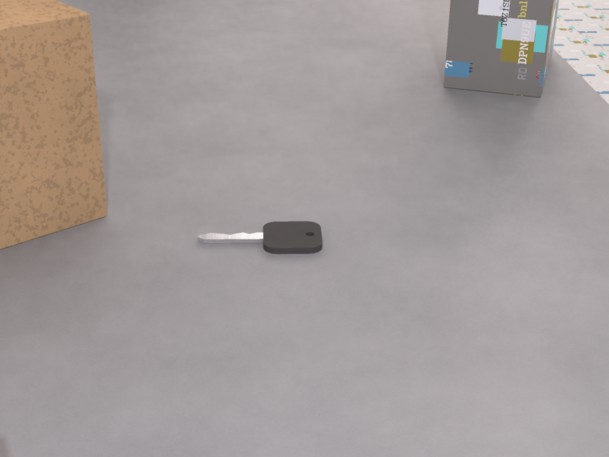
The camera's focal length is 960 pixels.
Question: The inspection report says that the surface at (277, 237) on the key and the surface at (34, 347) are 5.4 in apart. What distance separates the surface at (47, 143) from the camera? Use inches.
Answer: Depth: 18.4 in.

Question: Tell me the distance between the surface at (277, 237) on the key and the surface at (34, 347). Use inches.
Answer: It comes to 5.4 in.

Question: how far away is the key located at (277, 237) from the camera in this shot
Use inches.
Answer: The camera is 18.9 in from the key located at (277, 237).

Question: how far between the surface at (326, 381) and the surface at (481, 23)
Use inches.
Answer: Straight line: 15.1 in.

